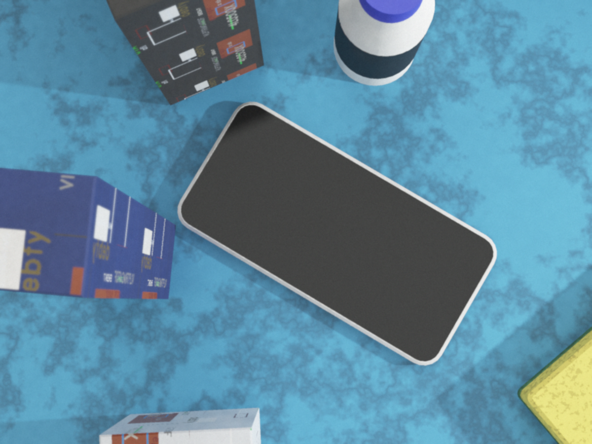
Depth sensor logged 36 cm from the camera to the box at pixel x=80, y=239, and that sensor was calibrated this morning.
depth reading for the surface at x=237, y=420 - 53 cm
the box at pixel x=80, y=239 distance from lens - 36 cm
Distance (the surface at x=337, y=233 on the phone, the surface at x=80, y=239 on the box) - 25 cm
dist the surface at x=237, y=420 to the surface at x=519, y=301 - 20 cm
